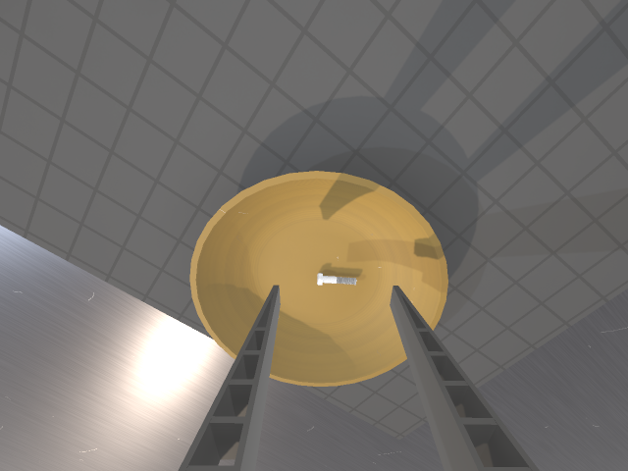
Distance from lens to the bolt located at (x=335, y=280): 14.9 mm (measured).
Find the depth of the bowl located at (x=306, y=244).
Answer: 14.6 centimetres
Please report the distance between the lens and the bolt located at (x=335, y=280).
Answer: That 14.9 mm doesn't fit this picture. I'd estimate 14.9 centimetres.
